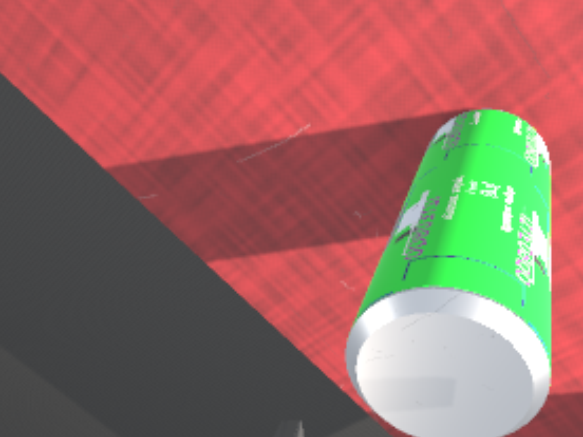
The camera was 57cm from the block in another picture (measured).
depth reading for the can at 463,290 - 13.5cm
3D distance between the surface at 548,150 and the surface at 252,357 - 159.4cm
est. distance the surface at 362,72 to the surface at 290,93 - 3.4cm
